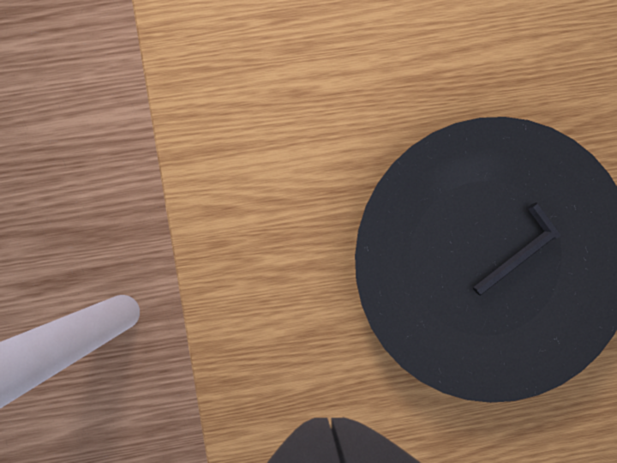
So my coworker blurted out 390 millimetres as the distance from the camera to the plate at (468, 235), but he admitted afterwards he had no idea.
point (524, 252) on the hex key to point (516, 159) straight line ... 75 millimetres
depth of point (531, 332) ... 301 millimetres
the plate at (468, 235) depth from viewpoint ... 301 millimetres
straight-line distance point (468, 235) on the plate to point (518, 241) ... 42 millimetres
